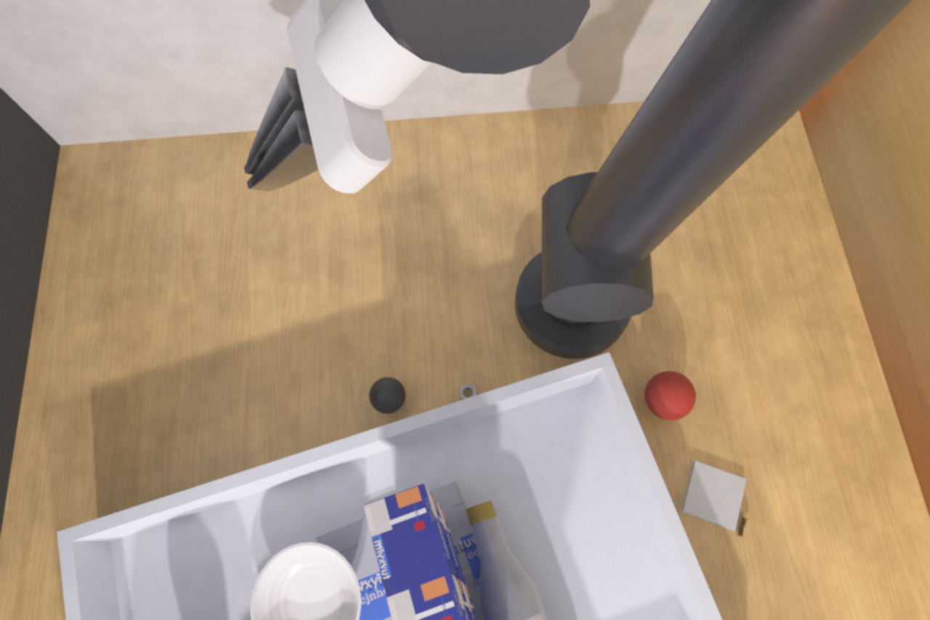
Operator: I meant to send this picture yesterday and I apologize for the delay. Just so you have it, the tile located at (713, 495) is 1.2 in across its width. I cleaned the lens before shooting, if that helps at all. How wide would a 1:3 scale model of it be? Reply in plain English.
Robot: That comes to 0.4 in.
